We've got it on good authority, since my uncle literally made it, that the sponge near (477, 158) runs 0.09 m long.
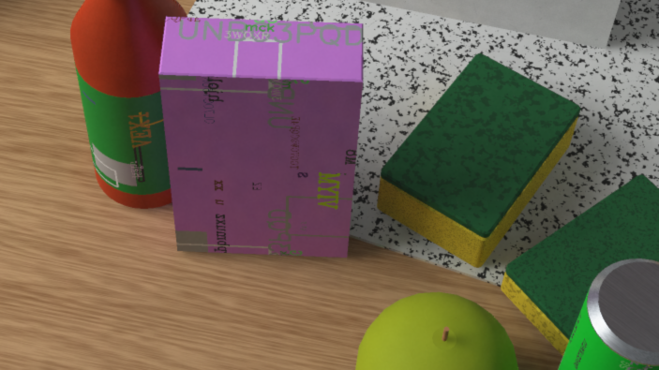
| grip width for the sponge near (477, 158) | 0.06 m |
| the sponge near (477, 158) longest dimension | 0.09 m |
